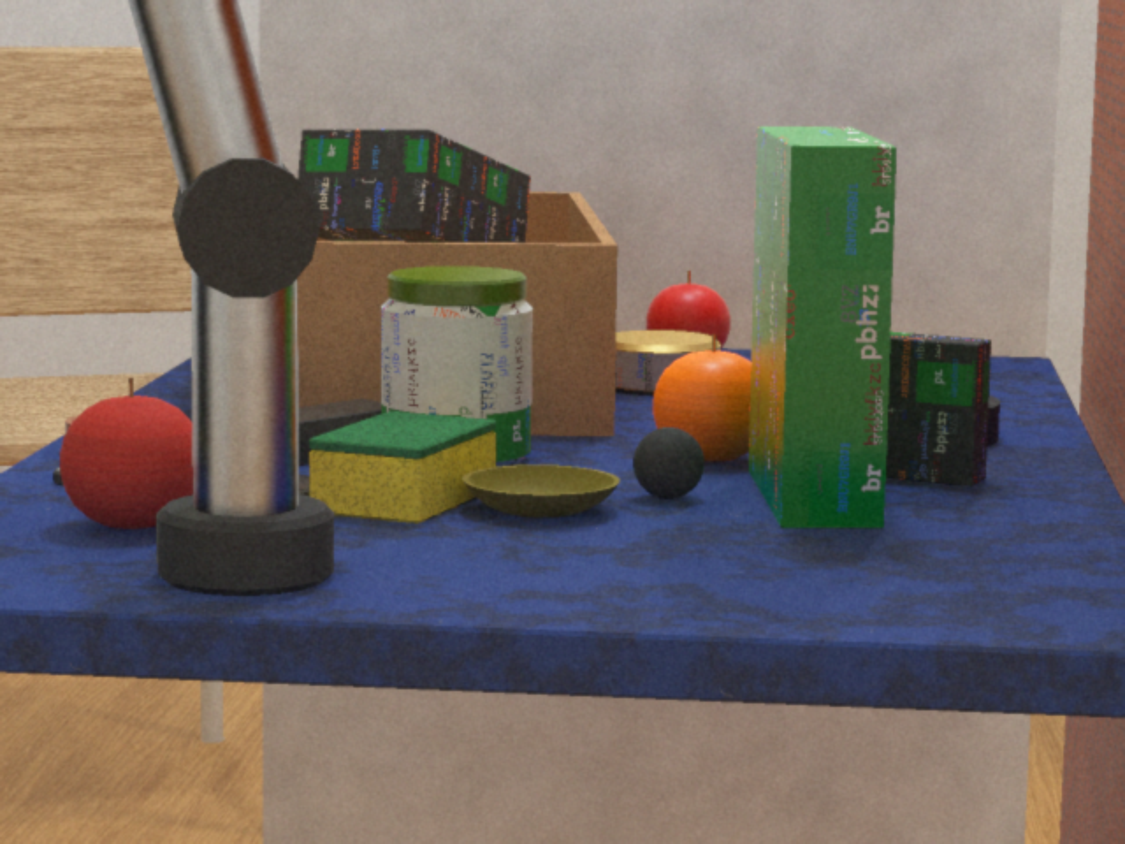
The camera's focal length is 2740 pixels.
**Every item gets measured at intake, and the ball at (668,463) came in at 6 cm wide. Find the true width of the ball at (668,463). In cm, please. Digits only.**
6

